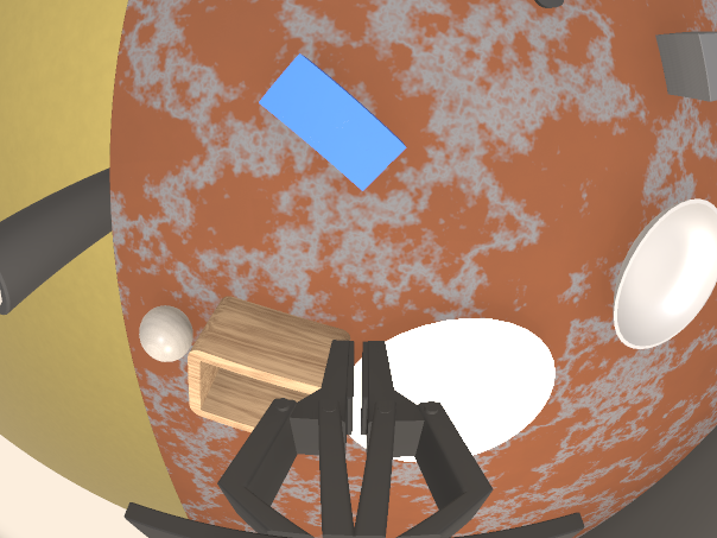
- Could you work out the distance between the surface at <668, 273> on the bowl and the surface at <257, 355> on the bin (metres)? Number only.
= 0.305
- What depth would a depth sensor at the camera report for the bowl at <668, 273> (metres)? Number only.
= 0.195
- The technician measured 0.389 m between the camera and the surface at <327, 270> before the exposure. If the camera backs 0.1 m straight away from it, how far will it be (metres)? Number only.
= 0.489
